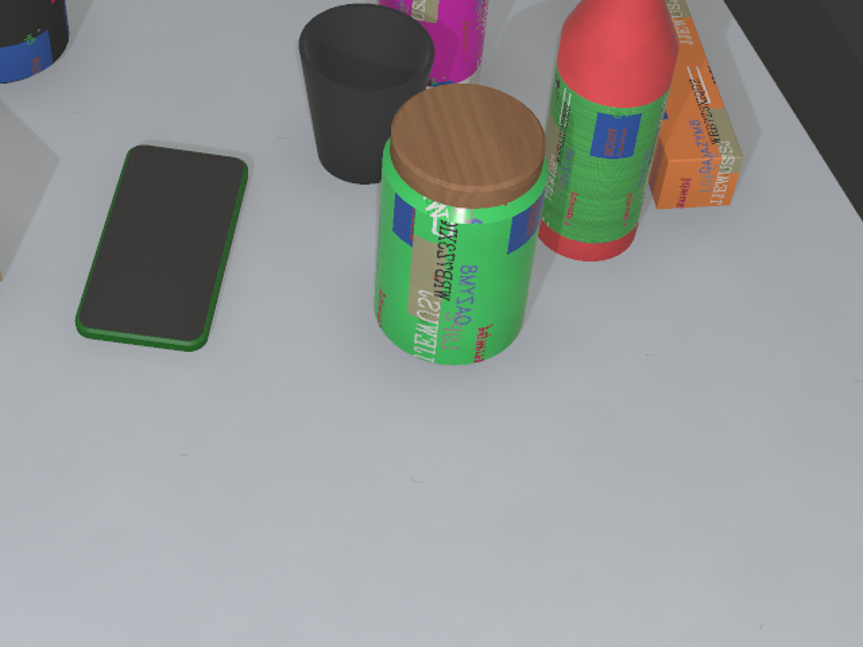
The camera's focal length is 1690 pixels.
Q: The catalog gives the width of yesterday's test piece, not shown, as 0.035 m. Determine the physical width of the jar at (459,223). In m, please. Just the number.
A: 0.079
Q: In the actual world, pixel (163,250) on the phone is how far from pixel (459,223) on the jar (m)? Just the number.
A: 0.195
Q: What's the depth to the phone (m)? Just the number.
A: 0.91
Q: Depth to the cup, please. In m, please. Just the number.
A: 0.966
